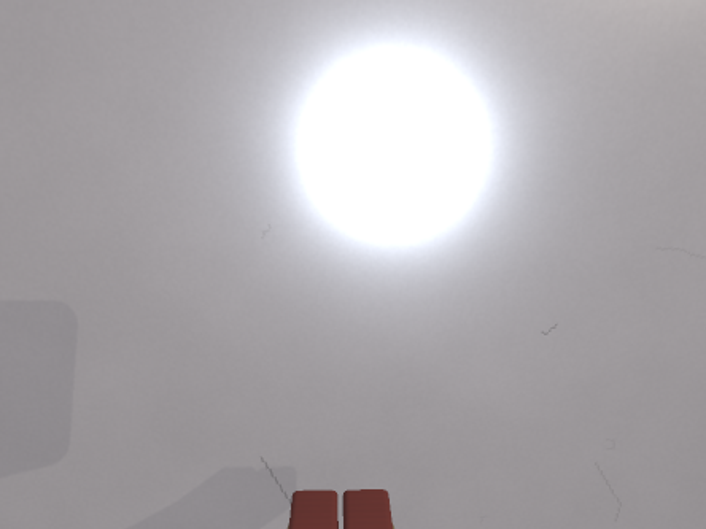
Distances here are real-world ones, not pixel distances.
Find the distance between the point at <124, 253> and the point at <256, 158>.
Estimated: 29 millimetres.
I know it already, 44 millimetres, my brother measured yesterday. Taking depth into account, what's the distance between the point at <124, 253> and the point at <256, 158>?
44 millimetres, going by the figure you gave.
